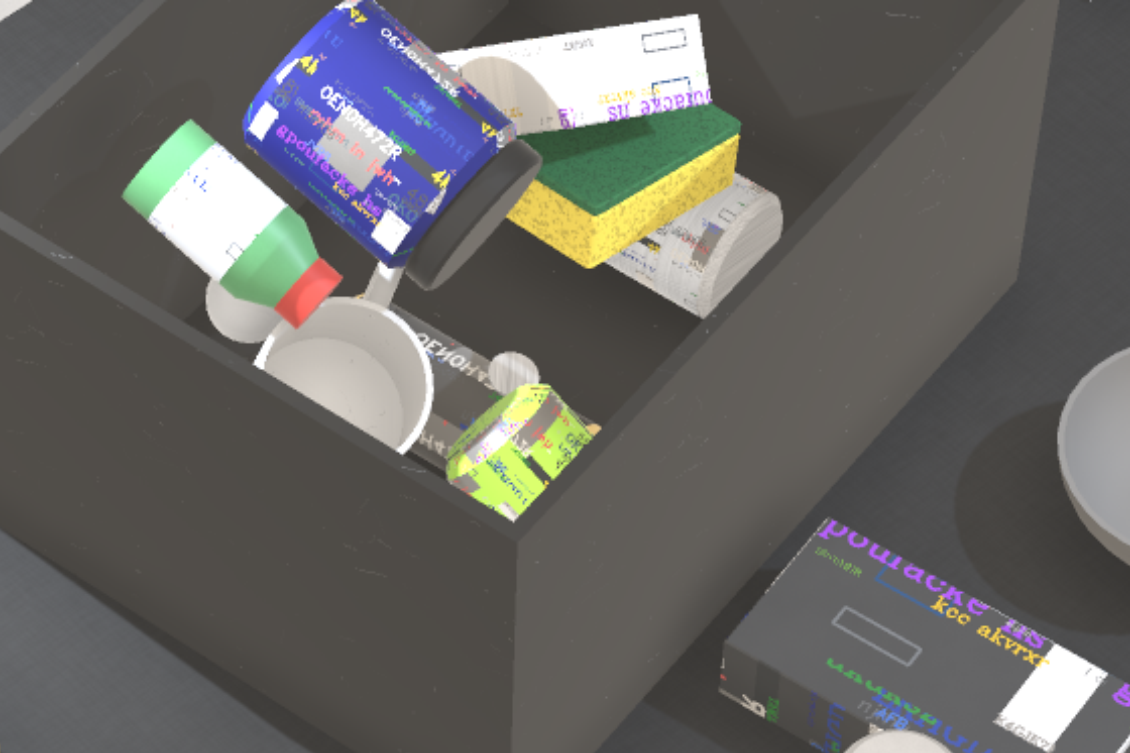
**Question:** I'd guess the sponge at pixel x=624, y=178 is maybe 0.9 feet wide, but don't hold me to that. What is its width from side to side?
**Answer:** About 0.2 feet.

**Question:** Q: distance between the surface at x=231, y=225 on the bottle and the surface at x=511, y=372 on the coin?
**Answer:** About 0.6 feet.

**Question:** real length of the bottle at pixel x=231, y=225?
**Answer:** About 0.3 feet.

